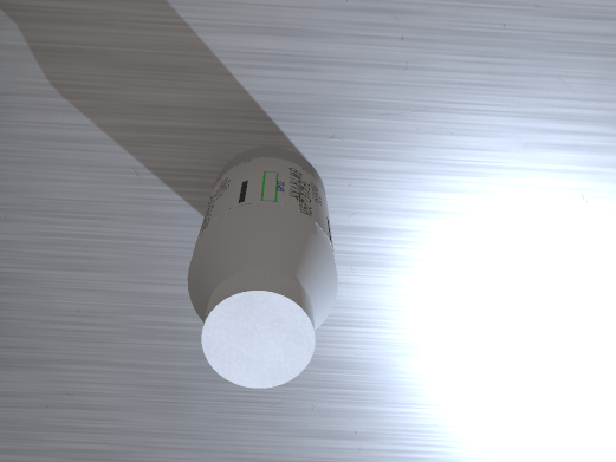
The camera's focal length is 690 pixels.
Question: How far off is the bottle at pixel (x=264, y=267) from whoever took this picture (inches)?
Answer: 7.5 inches

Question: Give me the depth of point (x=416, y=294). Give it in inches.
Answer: 11.7 inches

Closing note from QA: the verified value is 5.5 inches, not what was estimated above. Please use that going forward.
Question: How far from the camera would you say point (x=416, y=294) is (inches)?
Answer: 5.5 inches

